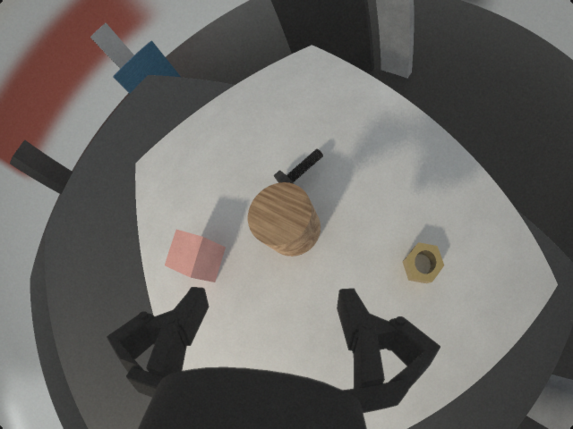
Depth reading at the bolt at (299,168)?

23 cm

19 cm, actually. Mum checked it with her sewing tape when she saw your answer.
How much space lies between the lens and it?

19 cm

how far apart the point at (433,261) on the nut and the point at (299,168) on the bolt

13 cm

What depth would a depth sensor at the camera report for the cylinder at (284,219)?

15 cm

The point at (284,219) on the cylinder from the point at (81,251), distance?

45 cm

